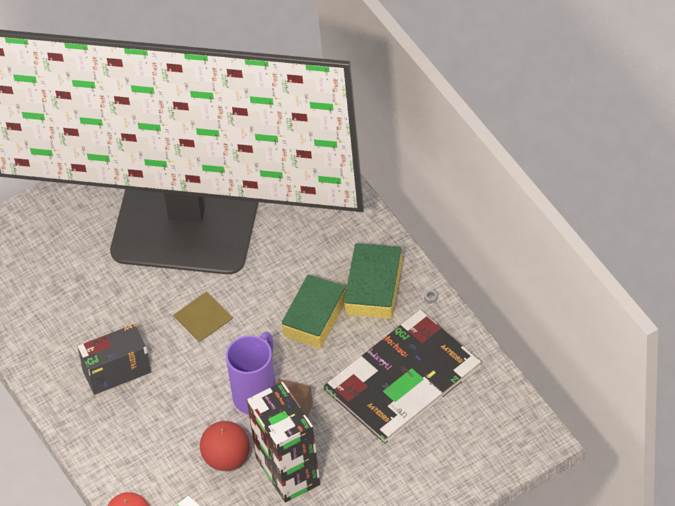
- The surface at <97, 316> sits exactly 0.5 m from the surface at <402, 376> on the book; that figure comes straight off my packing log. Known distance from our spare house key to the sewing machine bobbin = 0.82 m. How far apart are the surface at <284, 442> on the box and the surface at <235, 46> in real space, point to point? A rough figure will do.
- 1.9 m
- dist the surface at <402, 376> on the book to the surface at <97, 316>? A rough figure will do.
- 0.5 m
